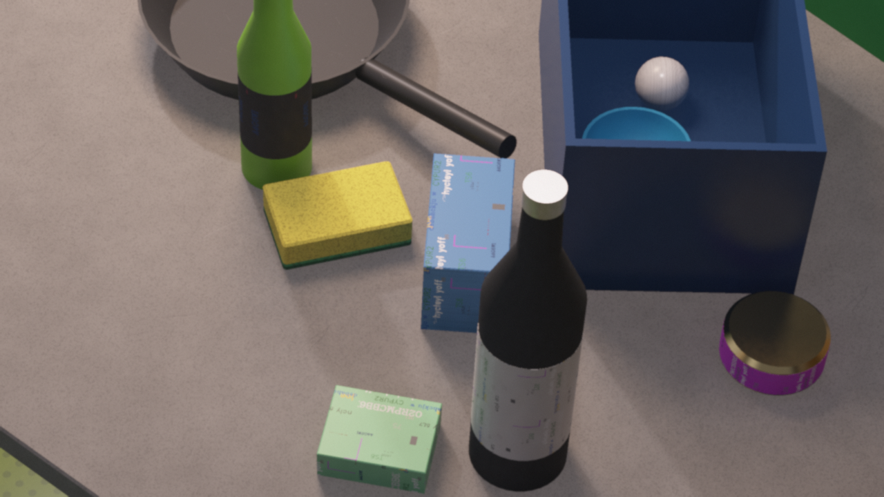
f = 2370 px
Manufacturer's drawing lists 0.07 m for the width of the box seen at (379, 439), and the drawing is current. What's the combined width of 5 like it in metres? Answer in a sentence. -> Going by the figure you gave, it's 0.35 m.
